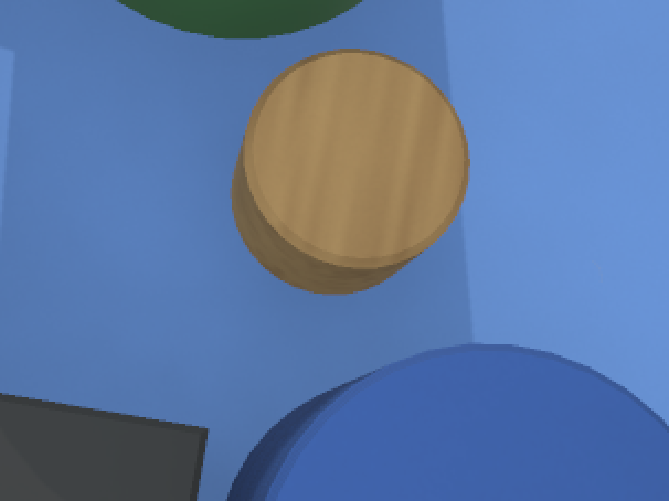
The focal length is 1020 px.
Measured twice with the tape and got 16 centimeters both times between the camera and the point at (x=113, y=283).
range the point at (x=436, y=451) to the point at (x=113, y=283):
6.8 centimeters
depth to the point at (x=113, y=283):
16 centimeters
